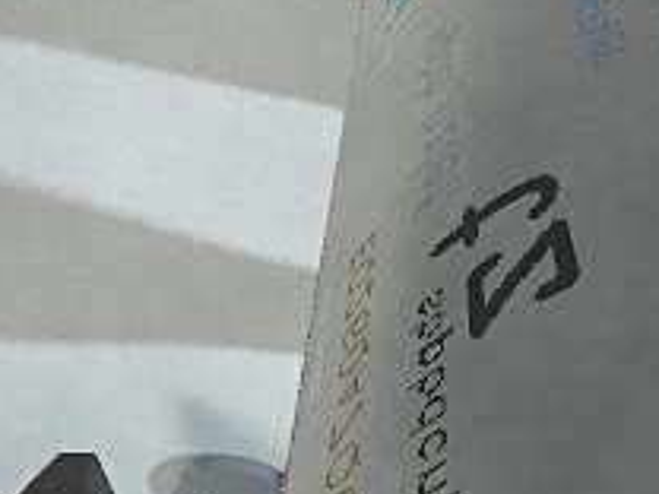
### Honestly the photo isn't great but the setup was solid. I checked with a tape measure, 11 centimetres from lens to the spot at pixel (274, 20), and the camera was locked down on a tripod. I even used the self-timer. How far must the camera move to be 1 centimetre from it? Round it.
Going by the figure you gave, it's 10 centimetres.

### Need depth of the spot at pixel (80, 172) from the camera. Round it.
Depth: 13 centimetres.

